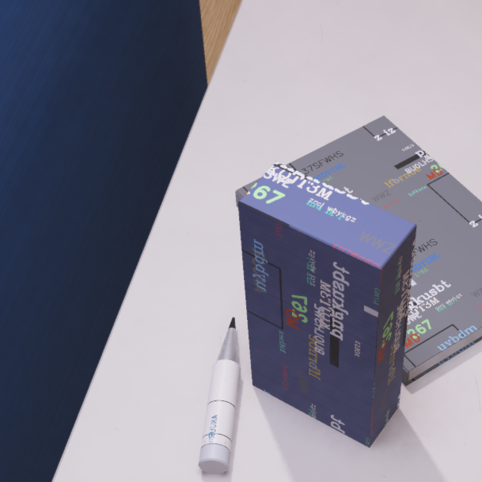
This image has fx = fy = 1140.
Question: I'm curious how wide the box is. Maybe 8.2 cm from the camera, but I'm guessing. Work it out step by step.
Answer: Distance from the camera ≈ 67.1 cm
Edge pixels: (246, 297), (407, 312)
Apparent size = √((407 - 246)² + (312 - 297)²) = 162 px
Physical size = distance from the camera · apparent size / focal length = 67.1 · 162 / 1140 = 9.5 cm
